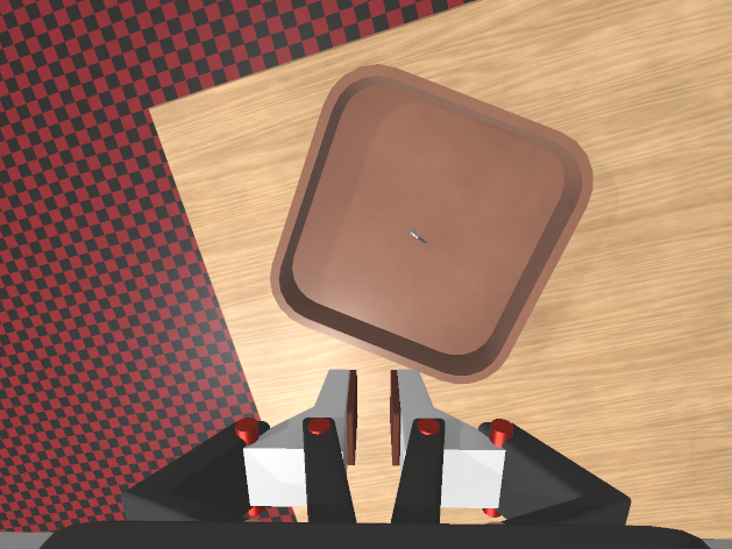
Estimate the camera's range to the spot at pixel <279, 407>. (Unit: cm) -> 45.6
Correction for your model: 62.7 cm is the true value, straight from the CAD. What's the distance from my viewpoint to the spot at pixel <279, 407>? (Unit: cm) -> 62.7
